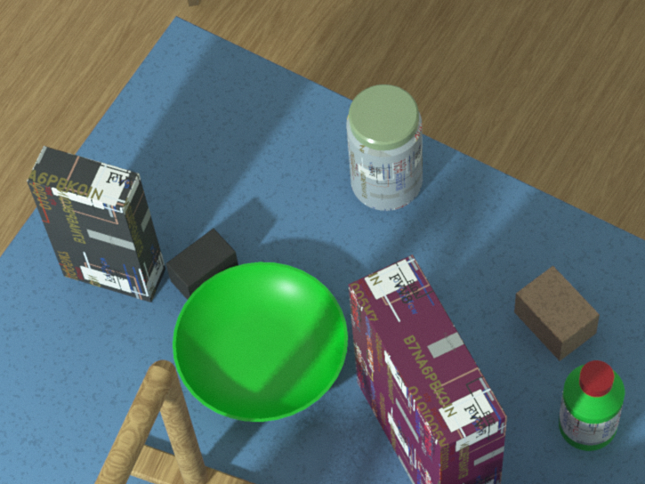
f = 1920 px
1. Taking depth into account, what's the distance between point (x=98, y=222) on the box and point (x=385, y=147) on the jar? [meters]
~0.3 m.
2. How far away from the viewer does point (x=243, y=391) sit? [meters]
~1.8 m.
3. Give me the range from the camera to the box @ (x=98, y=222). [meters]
~1.7 m.
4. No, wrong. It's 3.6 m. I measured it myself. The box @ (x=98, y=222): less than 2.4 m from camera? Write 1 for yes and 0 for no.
0
